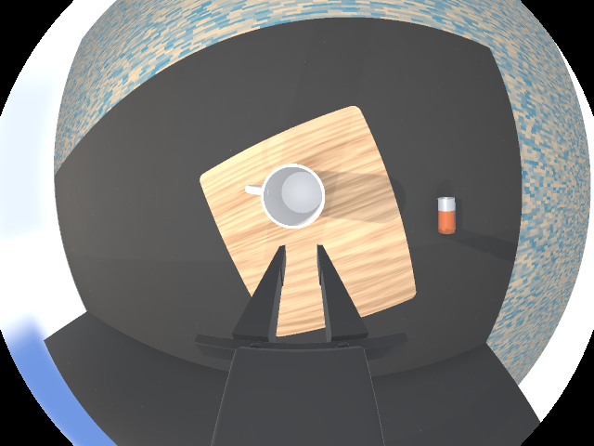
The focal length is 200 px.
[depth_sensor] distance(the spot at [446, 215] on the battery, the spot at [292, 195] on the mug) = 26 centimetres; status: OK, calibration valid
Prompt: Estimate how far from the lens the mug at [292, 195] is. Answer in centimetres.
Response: 31 cm

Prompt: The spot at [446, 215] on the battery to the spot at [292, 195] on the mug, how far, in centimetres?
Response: 26 cm

